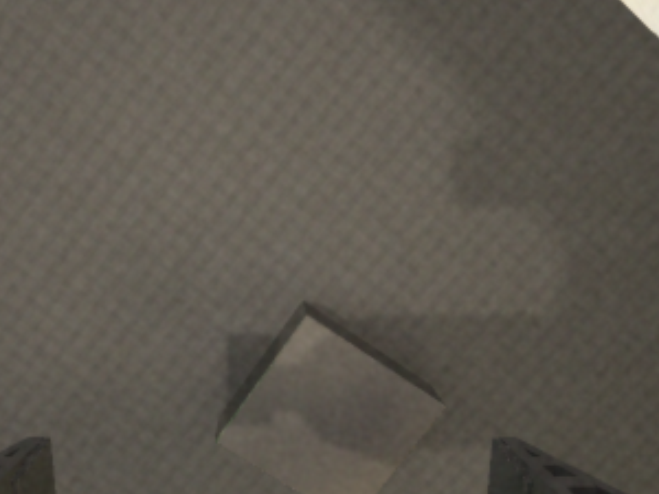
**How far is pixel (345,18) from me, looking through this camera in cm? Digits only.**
18.2

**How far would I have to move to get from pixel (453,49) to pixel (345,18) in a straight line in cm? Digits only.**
4.7

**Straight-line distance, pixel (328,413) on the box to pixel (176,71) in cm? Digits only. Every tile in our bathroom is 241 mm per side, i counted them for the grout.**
15.9

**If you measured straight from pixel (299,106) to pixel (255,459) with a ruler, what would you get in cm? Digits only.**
15.3

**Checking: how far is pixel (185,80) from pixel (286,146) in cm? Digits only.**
5.1

